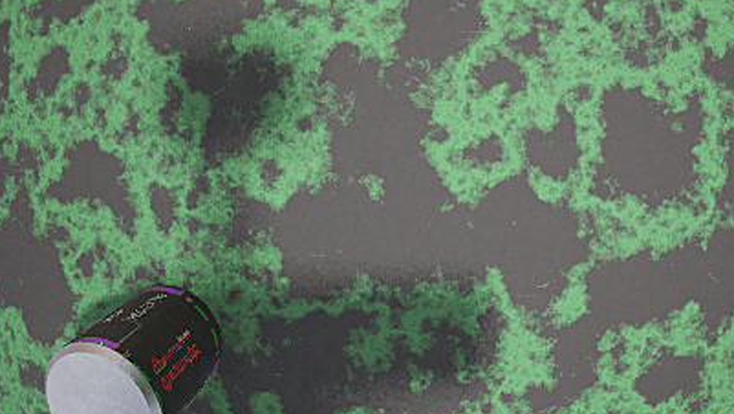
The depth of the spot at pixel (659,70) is 317 millimeters.
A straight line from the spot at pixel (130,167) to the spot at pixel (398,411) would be 239 millimeters long.
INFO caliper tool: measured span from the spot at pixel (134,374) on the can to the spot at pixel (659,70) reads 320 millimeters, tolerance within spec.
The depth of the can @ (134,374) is 240 millimeters.
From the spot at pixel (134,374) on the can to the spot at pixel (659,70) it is 320 millimeters.
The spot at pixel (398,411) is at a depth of 339 millimeters.
